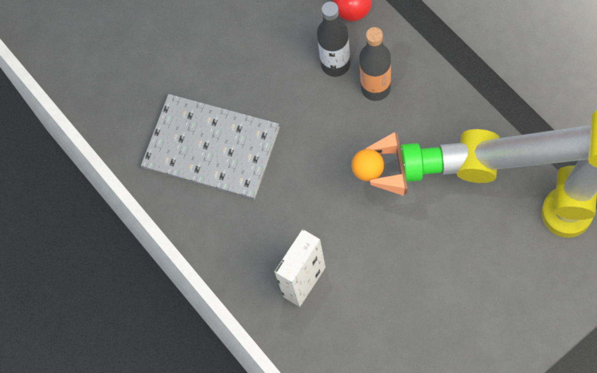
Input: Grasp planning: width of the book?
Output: roughly 17 centimetres
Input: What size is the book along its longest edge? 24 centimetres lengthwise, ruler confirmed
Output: 24 centimetres
